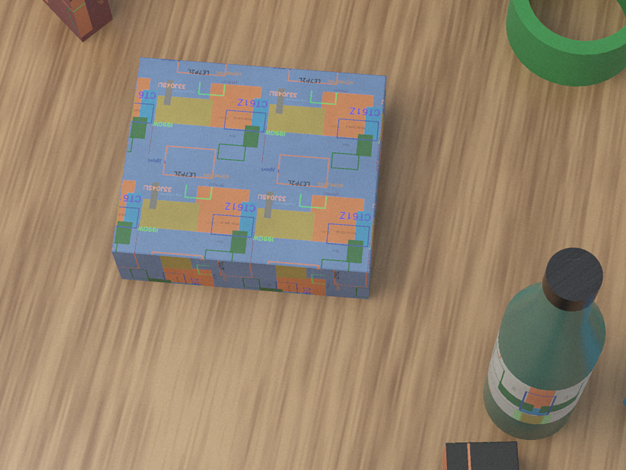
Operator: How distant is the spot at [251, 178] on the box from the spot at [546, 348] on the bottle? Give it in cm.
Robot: approx. 26 cm
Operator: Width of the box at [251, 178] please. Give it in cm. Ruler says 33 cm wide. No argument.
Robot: 33 cm
